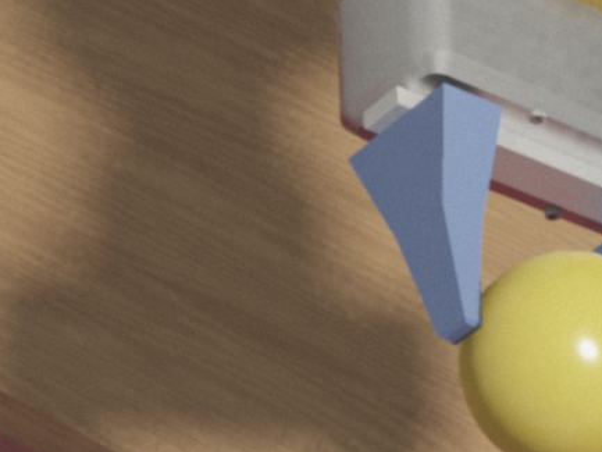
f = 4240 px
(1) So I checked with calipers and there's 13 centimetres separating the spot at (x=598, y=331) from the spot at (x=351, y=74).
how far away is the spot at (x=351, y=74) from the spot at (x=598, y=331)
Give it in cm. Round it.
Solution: 13
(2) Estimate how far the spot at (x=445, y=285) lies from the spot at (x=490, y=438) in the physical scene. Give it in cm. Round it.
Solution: 5
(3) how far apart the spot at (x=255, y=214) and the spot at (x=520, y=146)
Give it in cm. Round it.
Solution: 39
